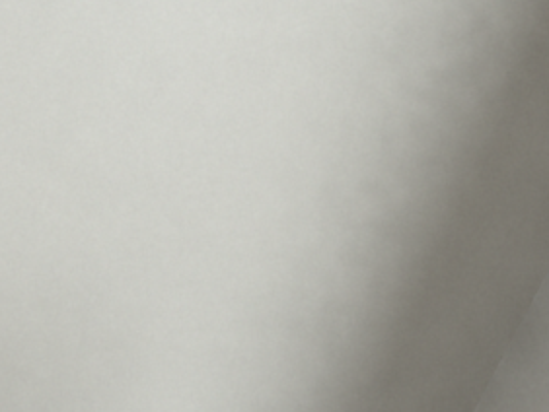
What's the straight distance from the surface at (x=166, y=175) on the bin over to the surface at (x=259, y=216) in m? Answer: approximately 0.022 m
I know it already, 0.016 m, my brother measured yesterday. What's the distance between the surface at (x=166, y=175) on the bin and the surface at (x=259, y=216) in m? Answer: 0.016 m
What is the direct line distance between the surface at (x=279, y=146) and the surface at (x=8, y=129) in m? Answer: approximately 0.04 m
